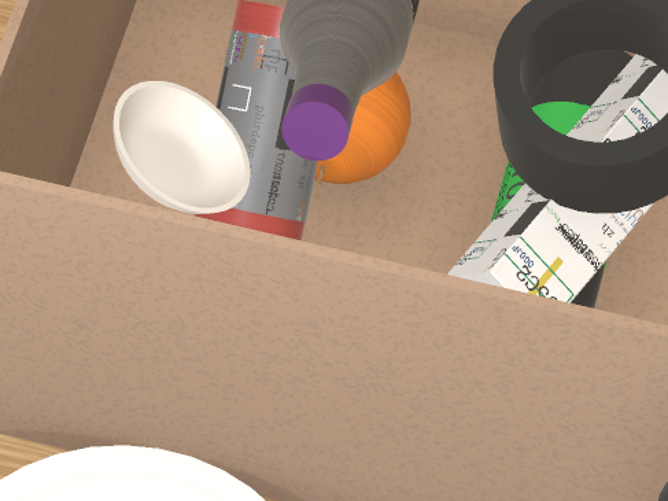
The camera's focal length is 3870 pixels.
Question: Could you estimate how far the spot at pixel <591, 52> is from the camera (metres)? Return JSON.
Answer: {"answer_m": 1.94}

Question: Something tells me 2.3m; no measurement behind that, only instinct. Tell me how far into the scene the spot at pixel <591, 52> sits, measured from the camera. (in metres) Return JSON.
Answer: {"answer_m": 1.94}

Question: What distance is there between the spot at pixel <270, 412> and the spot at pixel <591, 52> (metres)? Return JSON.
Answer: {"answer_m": 0.27}

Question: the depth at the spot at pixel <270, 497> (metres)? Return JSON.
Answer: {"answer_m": 1.86}

